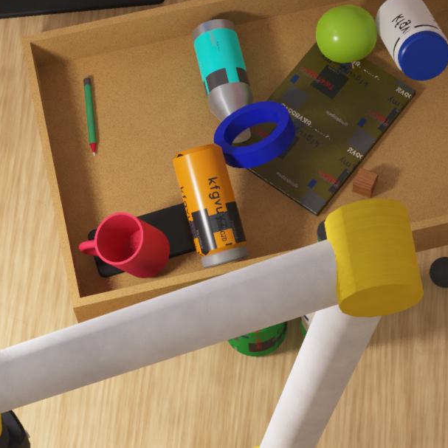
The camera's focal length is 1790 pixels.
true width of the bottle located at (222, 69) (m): 0.06
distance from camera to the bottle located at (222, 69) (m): 2.39
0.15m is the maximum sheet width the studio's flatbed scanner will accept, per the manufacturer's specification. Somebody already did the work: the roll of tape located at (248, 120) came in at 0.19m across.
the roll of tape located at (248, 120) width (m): 0.19
